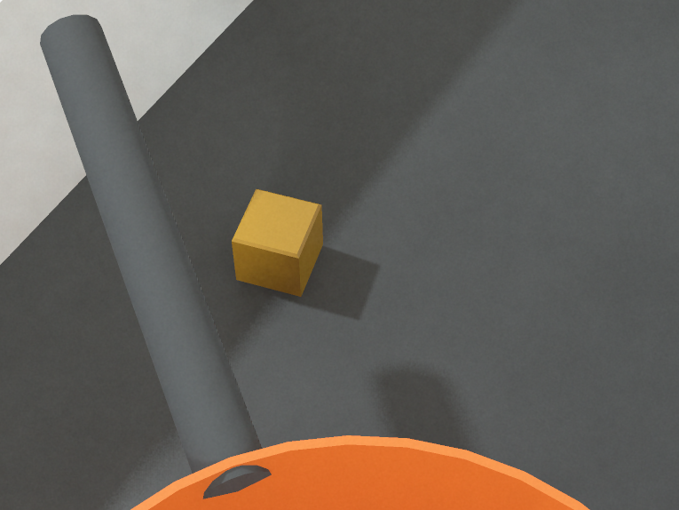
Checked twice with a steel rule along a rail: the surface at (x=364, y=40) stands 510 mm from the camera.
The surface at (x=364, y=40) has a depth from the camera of 510 mm.
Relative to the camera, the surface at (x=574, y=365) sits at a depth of 426 mm.
